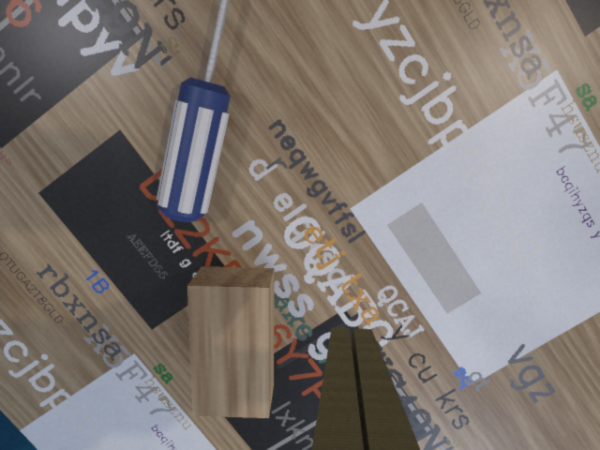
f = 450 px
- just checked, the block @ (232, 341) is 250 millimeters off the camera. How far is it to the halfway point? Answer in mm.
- 125 millimeters.
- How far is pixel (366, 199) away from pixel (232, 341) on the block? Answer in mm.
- About 110 millimeters.
